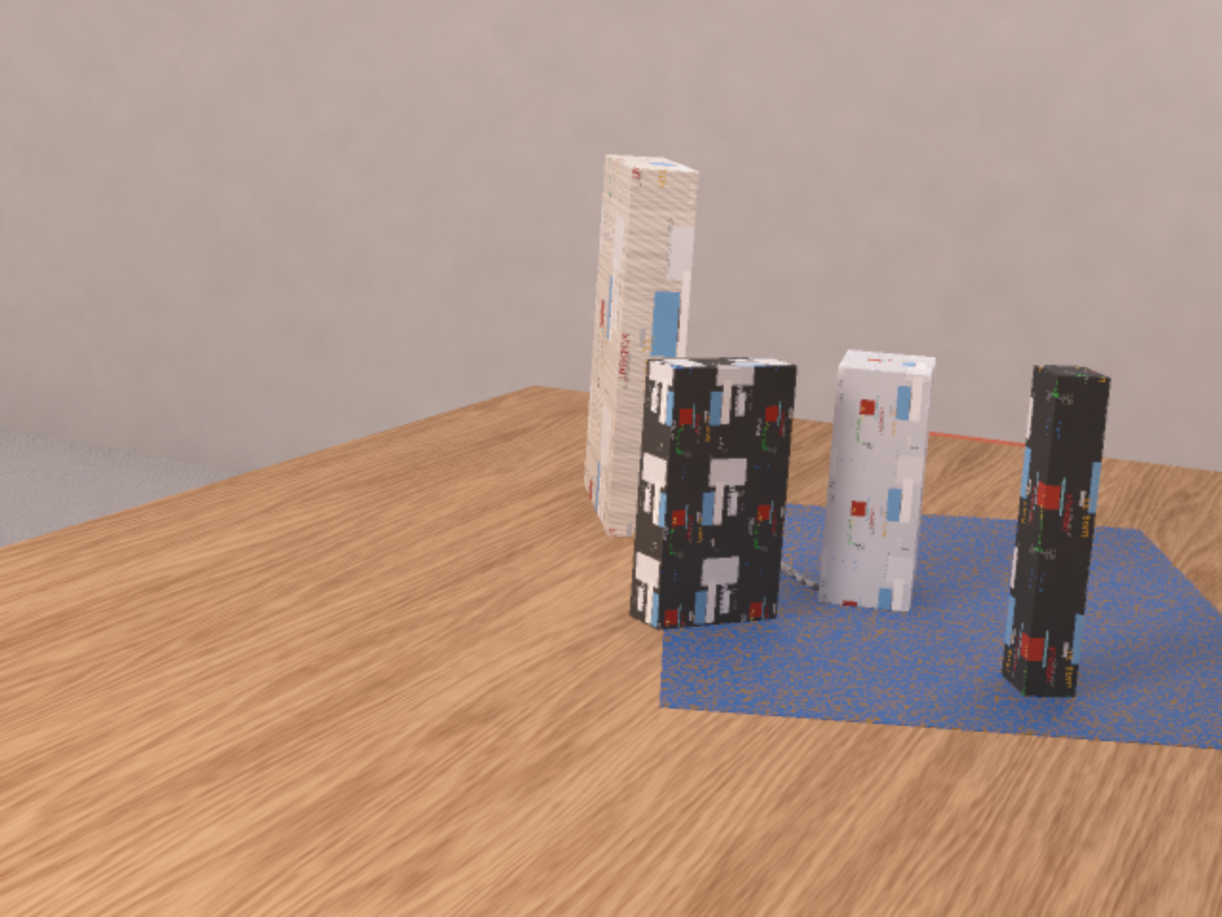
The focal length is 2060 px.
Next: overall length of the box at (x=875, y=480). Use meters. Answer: 0.18 metres
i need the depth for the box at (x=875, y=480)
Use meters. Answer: 1.45 metres
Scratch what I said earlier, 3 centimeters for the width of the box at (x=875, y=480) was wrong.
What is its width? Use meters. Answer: 0.07 metres
